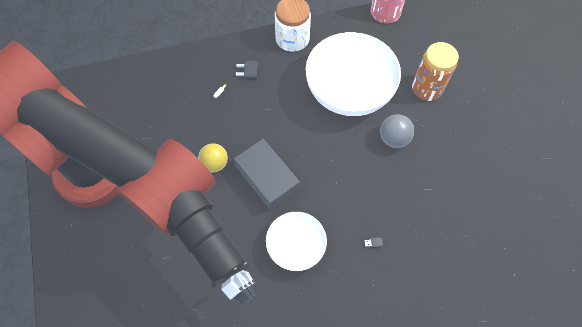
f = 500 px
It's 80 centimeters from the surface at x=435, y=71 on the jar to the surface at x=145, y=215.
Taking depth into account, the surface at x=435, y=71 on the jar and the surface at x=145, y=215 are 80 centimeters apart.
